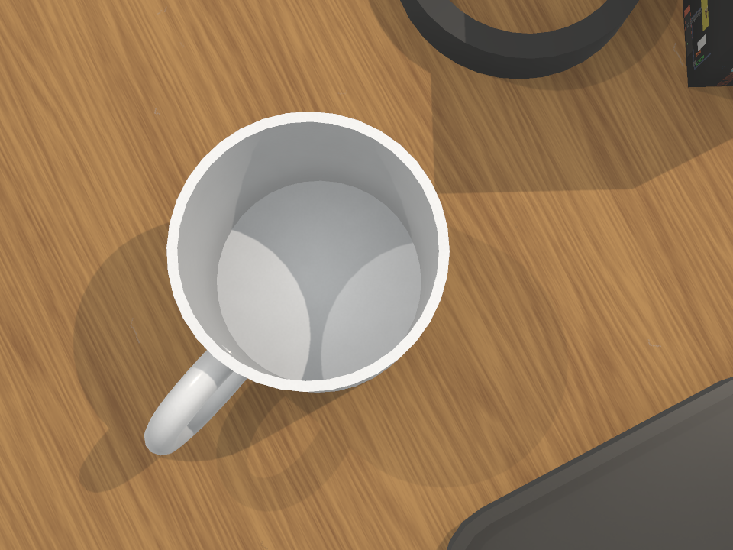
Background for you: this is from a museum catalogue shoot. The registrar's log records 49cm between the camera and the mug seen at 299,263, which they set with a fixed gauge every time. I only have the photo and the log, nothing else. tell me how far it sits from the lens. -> 49cm
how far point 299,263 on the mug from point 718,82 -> approximately 21.9cm
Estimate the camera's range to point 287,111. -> approximately 50.4cm
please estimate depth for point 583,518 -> approximately 47.9cm
